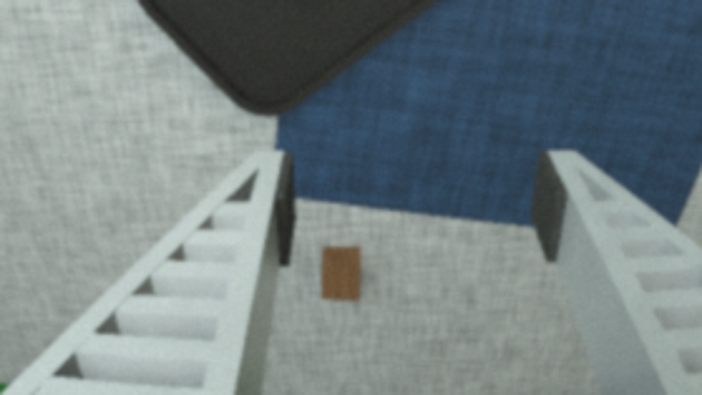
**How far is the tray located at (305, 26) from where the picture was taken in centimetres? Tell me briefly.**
Estimated at 43.5 cm.

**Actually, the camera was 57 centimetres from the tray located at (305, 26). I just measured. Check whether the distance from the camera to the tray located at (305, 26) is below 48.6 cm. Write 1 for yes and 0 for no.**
0

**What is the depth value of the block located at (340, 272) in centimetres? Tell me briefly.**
67.7 cm from the camera.

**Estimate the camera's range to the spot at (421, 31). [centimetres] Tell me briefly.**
That's 57.3 cm.

